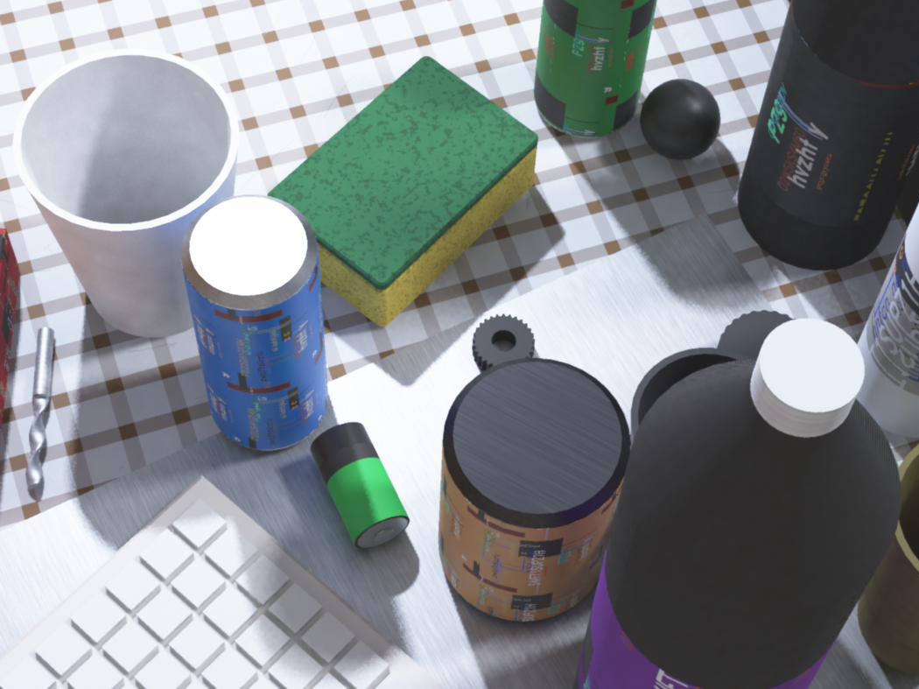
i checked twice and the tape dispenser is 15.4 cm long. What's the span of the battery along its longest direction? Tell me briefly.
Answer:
Looks like 5.5 cm.
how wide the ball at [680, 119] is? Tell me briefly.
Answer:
About 3.8 cm.
